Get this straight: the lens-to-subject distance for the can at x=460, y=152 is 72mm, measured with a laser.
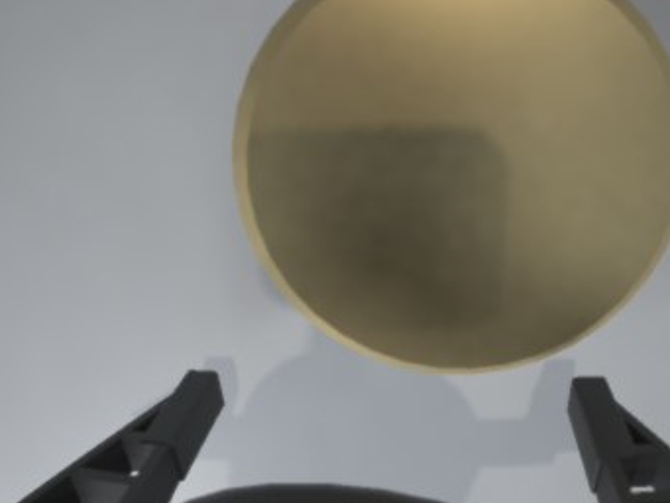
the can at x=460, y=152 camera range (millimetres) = 72
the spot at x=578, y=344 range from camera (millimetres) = 110
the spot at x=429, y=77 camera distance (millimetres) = 69
